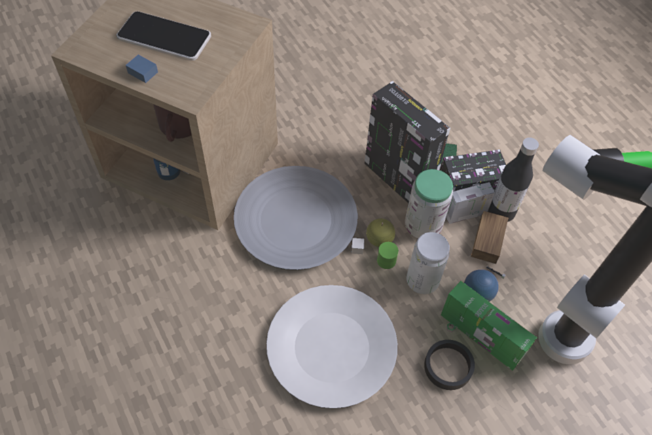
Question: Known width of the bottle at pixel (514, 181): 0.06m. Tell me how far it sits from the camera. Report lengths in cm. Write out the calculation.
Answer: Actual span = 6.0 cm (as stated)
Edges: (502, 172), (529, 184)
Apparent span = √((529 − 502)² + (184 − 172)²) = 30 px
Focal length ≈ 700 px
Distance from the camera = focal length × actual span / apparent span = 700 × 6.0 / 30 = 140.0 cm
